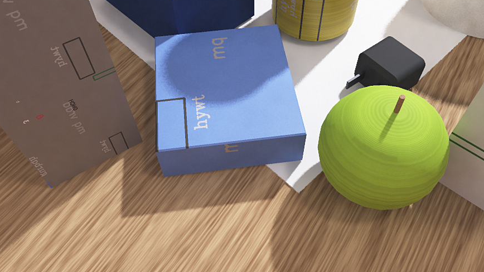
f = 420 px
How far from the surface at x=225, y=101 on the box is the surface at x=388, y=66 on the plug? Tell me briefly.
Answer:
Around 102mm, point to point.
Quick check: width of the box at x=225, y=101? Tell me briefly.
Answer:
I'd estimate 80mm.
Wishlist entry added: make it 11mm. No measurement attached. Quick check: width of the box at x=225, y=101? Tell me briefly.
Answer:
Around 80mm across.
